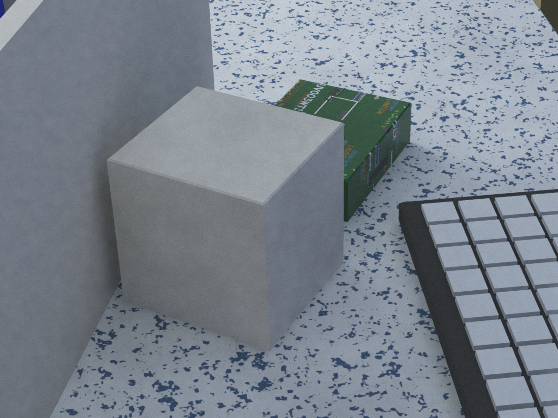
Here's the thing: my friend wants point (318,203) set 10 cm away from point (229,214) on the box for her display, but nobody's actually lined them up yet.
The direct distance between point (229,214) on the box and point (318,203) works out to 6 cm.
